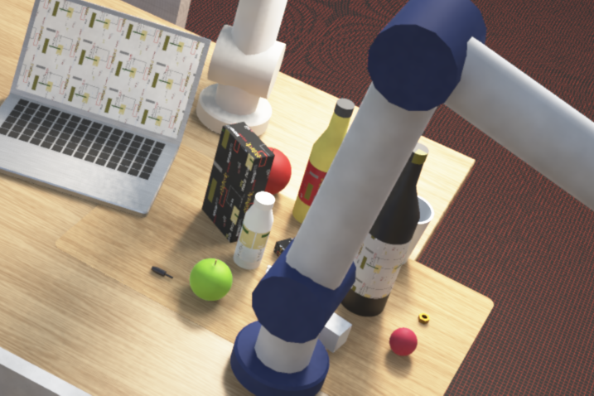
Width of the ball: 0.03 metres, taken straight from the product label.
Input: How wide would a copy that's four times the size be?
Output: That would be 0.12 metres.
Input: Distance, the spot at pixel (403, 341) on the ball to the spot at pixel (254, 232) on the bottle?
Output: Measured point to point, the spot at pixel (403, 341) on the ball and the spot at pixel (254, 232) on the bottle are 0.21 metres apart.
